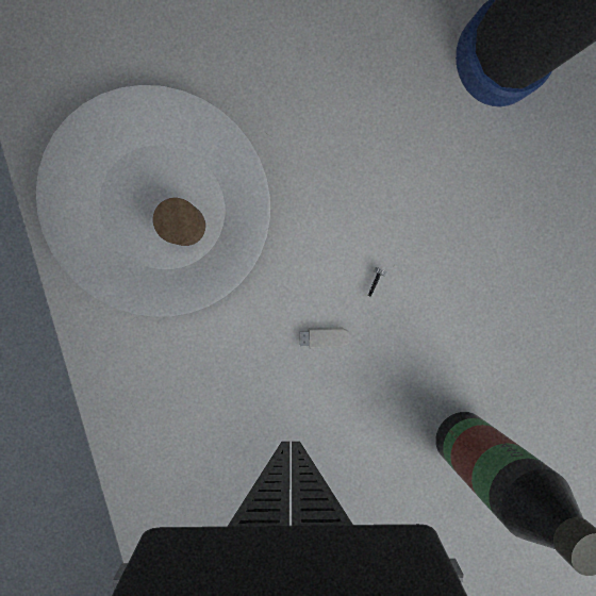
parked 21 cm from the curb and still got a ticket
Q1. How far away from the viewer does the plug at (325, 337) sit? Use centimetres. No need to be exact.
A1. 31 cm.

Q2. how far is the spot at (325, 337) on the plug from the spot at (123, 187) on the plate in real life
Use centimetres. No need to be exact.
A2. 23 cm.

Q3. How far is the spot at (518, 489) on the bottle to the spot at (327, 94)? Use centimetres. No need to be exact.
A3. 37 cm.

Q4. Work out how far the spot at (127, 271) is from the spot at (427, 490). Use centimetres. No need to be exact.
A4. 38 cm.

